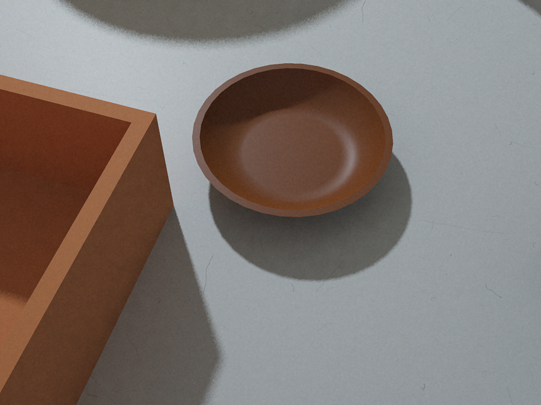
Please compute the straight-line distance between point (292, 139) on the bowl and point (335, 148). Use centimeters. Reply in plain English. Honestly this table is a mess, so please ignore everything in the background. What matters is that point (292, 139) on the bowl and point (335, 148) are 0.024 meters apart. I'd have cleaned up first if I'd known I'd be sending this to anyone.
I get 2.4 cm.
